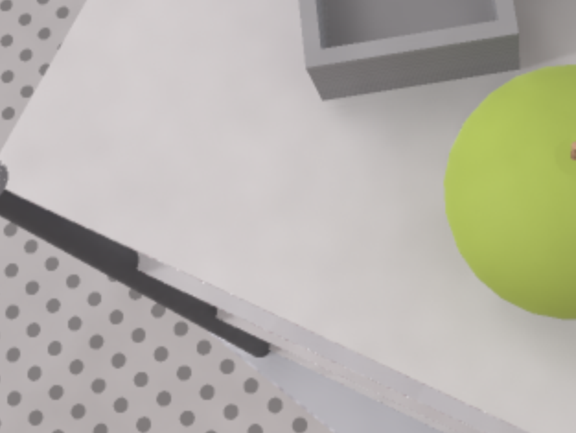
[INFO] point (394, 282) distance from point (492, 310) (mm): 36
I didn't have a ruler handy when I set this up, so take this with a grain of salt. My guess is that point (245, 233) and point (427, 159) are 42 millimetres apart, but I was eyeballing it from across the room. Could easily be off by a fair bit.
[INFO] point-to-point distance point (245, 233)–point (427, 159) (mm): 72
